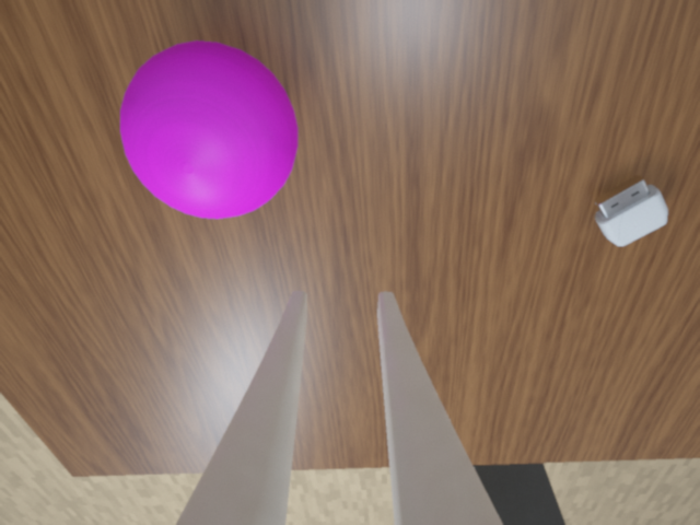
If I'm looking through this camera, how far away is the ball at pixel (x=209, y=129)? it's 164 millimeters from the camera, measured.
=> 164 millimeters
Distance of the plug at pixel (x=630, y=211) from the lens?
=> 251 millimeters
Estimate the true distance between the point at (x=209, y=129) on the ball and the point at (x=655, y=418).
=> 440 millimeters
